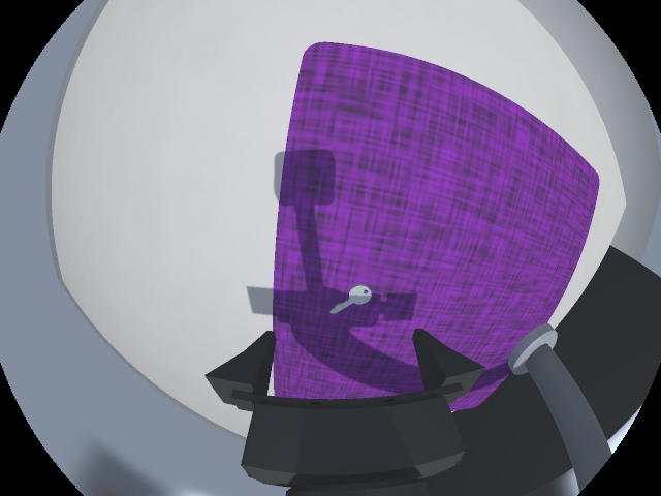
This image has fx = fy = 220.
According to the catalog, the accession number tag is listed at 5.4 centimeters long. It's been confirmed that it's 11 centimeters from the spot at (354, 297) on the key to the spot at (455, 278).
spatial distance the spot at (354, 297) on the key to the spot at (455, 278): 11 centimeters.
